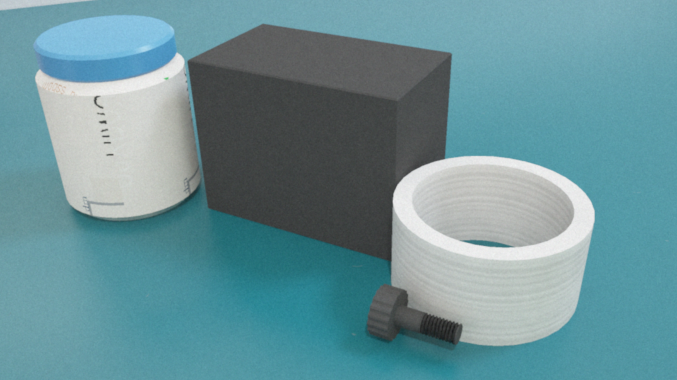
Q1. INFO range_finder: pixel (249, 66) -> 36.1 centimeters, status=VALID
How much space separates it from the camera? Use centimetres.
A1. 36.1 centimeters.

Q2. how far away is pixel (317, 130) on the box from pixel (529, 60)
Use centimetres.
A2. 34.6 centimeters.

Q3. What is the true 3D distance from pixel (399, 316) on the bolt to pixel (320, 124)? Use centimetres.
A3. 10.5 centimeters.

